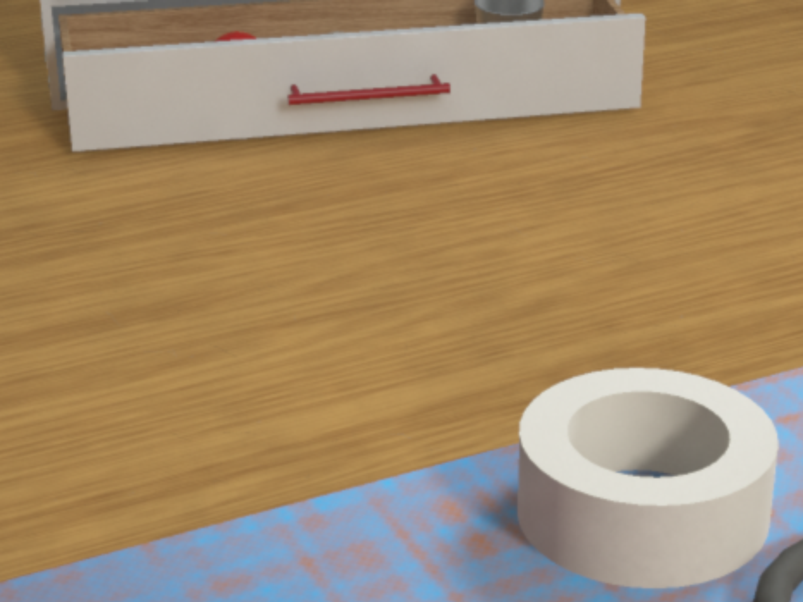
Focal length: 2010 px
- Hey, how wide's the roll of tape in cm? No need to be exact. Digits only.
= 5
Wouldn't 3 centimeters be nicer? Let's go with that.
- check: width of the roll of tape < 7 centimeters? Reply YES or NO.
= YES
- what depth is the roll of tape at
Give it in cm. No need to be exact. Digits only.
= 37
